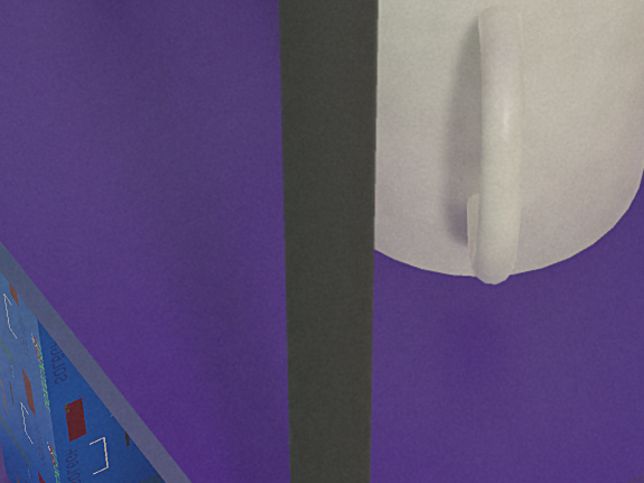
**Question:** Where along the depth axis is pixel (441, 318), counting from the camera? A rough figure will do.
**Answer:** approx. 67 centimeters

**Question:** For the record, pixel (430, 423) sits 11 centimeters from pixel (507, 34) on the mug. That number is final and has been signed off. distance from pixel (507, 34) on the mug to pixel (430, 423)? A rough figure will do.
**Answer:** 11 centimeters

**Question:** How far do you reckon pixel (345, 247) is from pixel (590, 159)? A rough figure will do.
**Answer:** approx. 19 centimeters

